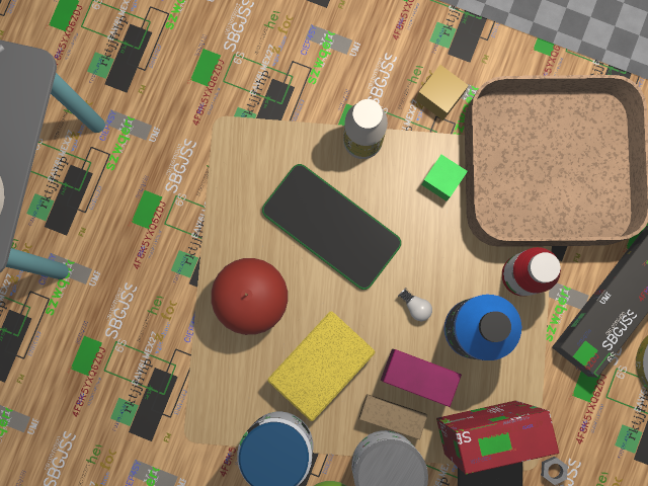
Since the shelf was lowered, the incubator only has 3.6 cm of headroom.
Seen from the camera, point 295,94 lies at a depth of 114.3 cm.
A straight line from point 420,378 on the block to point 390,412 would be 6 cm long.
